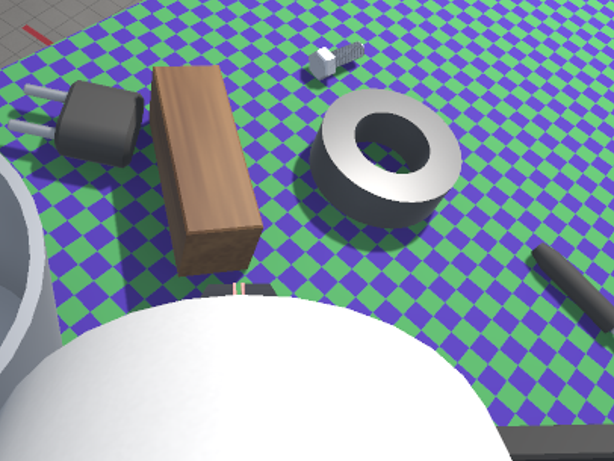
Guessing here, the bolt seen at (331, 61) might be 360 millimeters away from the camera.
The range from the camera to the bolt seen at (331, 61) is 285 millimeters.
